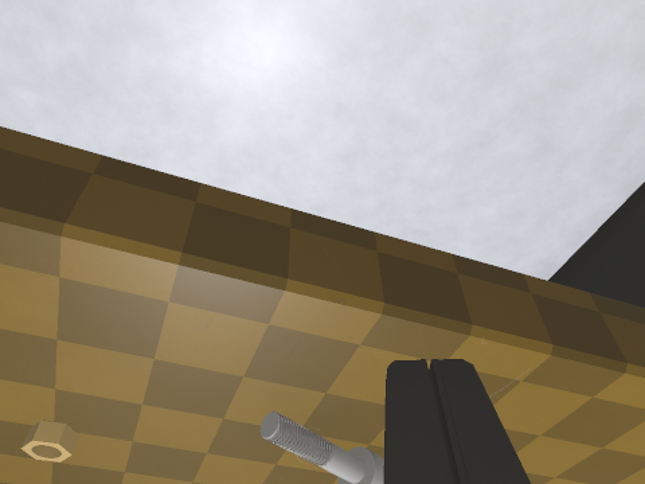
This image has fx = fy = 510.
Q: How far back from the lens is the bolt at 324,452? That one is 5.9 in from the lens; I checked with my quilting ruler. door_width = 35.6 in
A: 5.9 in
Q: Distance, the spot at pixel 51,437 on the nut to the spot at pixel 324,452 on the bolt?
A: 3.2 in
